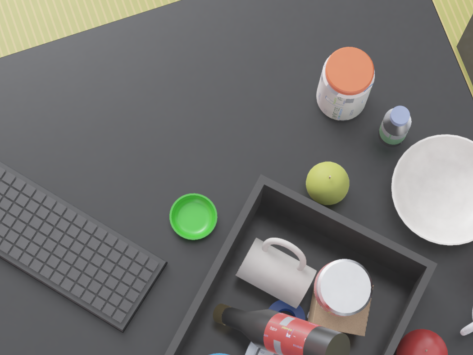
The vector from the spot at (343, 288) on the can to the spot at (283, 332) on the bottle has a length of 0.4 feet.
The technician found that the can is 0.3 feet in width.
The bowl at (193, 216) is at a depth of 8.1 feet.
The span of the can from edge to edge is 0.3 feet.
